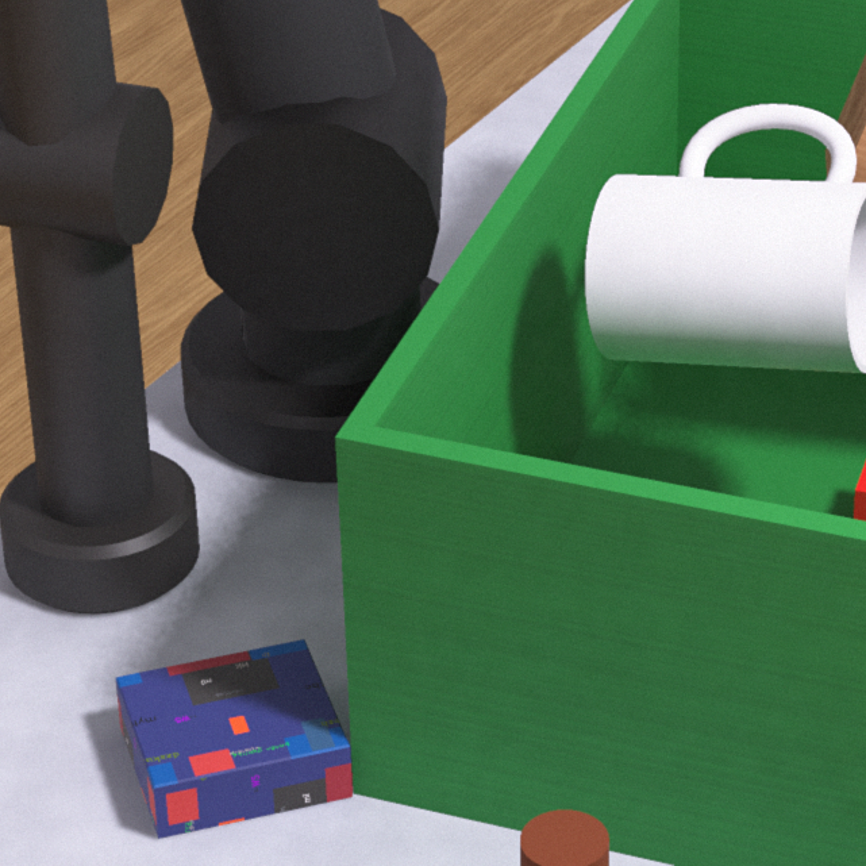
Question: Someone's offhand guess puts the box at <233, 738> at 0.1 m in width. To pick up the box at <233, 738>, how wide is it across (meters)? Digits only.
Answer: 0.08

